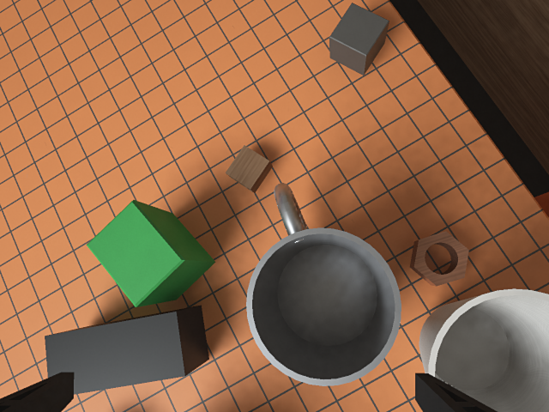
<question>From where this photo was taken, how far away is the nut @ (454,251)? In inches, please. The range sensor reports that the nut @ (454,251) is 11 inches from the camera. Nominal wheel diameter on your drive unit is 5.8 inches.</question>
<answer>11</answer>
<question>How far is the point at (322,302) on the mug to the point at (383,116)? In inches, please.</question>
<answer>5.9</answer>
